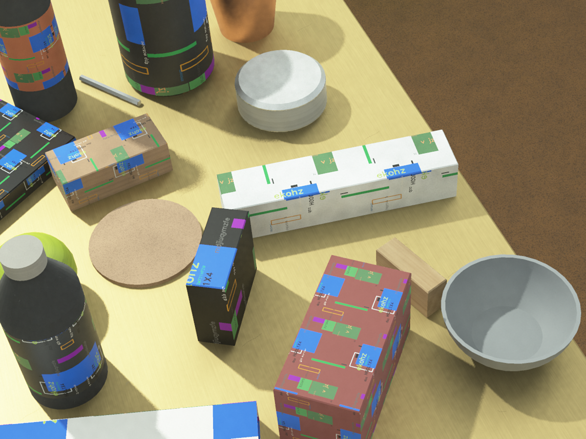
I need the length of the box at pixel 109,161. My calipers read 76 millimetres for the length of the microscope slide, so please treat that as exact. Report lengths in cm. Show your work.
Depth ≈ 96.1 cm
Edge pixels: (55, 183), (164, 139)
Apparent span = sqrt((164 - 55)^2 + (183 - 139)^2) = 118 px
Focal length ≈ 1100 px
Physical span = depth * apparent span / focal length = 96.1 * 118 / 1100 = 10.3 cm
